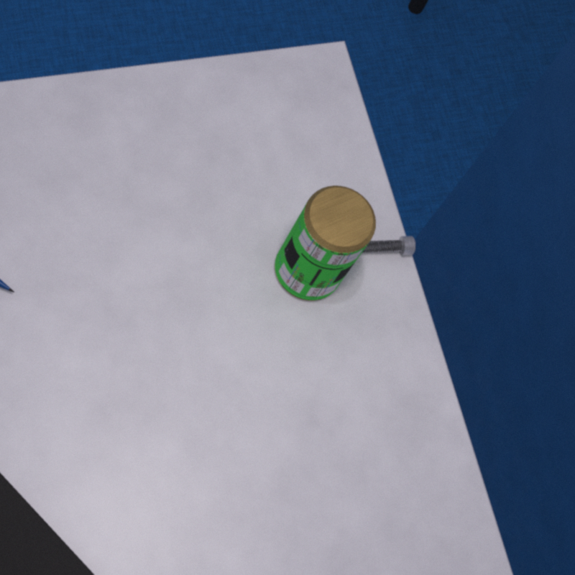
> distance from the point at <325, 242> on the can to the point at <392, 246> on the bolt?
0.16m.
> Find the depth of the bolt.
1.4m.
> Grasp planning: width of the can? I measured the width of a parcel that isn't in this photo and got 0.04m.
0.06m.
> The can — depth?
1.26m.
